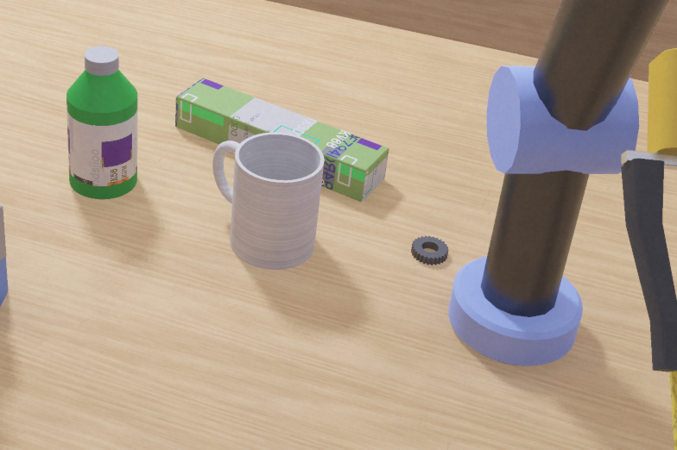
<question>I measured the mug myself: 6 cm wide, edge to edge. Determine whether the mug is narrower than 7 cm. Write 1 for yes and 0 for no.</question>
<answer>1</answer>
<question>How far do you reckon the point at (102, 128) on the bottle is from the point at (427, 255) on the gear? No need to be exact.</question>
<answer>Straight line: 23 cm.</answer>
